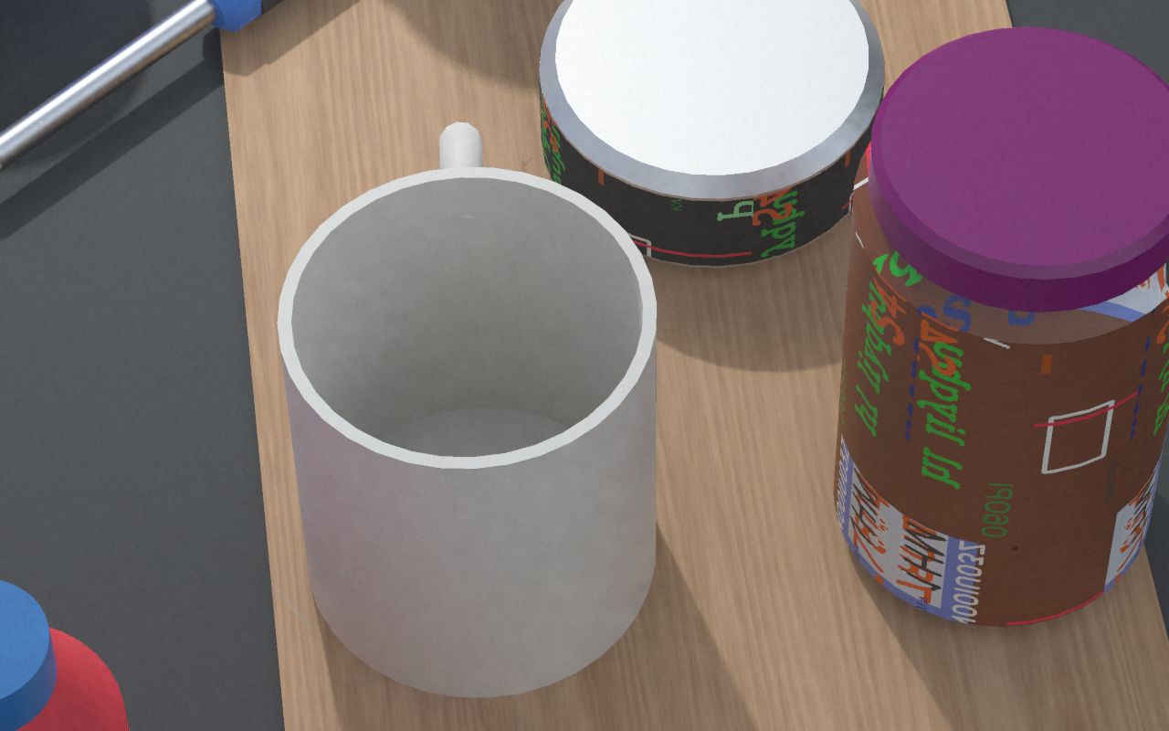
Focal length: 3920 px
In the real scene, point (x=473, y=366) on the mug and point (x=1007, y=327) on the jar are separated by 16.1cm, point to point.
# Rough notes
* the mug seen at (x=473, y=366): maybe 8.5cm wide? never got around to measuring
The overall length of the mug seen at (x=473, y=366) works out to 13cm.
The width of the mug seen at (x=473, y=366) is 8cm.
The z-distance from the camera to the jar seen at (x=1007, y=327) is 80.9cm.
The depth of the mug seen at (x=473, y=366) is 92.3cm.
